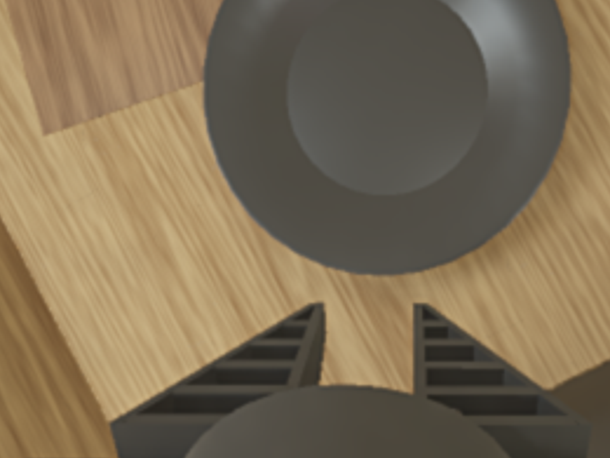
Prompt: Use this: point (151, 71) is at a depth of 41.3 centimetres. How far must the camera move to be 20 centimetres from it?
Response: 21.3 centimetres

